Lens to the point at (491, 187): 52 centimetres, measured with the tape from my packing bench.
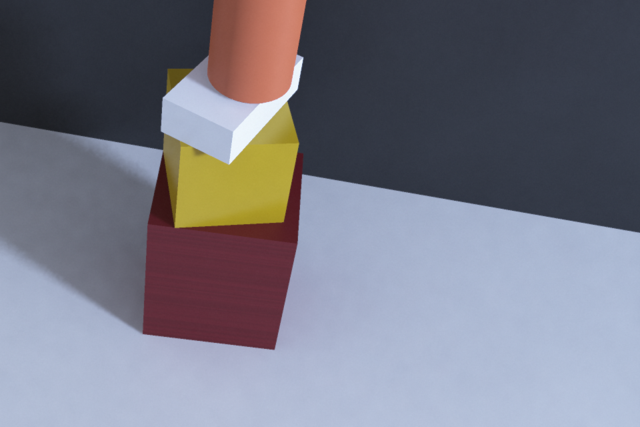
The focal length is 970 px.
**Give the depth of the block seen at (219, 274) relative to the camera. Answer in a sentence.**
The block seen at (219, 274) has a depth from the camera of 40.5 centimetres.

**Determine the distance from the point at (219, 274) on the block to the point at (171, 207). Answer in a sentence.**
From the point at (219, 274) on the block to the point at (171, 207) it is 3.6 centimetres.

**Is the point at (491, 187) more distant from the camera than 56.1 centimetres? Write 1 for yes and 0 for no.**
0

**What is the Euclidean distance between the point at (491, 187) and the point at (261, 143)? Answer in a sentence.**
Measured point to point, the point at (491, 187) and the point at (261, 143) are 19.7 centimetres apart.

